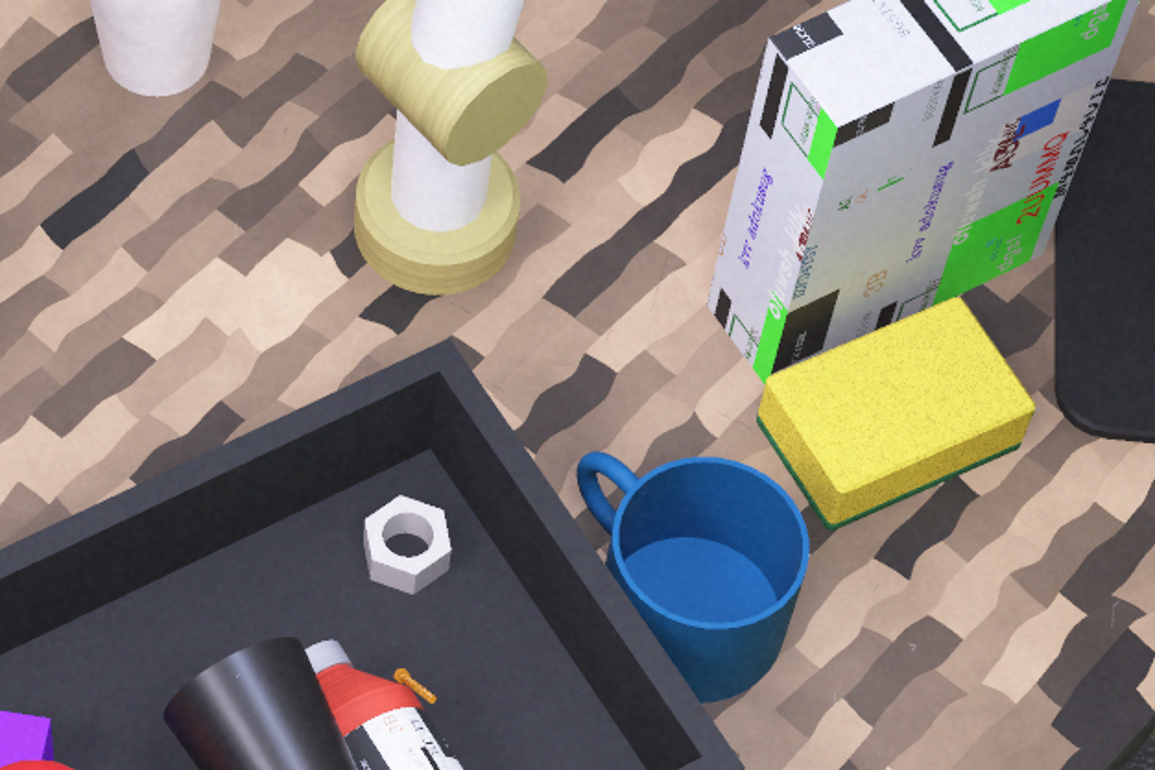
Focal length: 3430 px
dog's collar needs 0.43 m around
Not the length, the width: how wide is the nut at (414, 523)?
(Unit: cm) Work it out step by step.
Distance from the camera ≈ 164.6 cm
Edges: (364, 544), (449, 544)
Span in the image = 449 - 364 = 85 px
Physical span = distance from the camera × span in the image / focal length = 164.6 × 85 / 3430 = 4.1 cm
